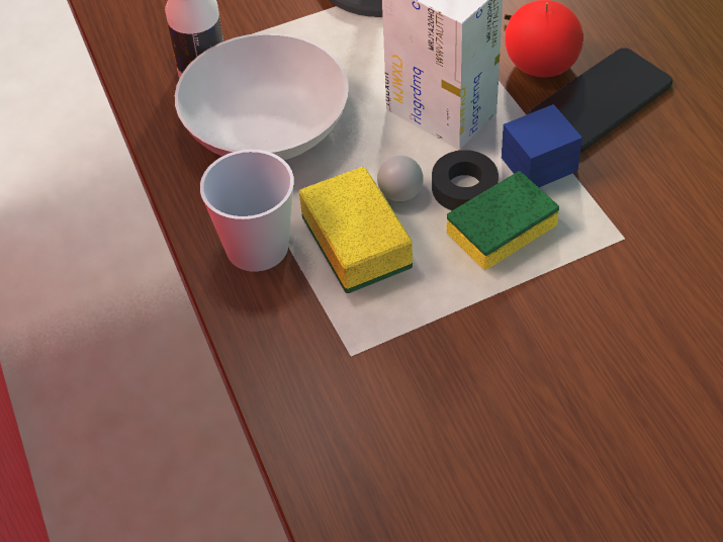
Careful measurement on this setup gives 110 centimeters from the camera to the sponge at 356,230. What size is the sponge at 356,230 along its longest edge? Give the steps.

Distance from the camera = 110.0 cm, as given
Edges: (328, 179), (385, 278)
Span in the image = sqrt((385 - 328)^2 + (278 - 179)^2) = 114 px
Focal length ≈ 1270 px
Physical span = distance from the camera * span in the image / focal length = 110.0 * 114 / 1270 = 9.9 cm
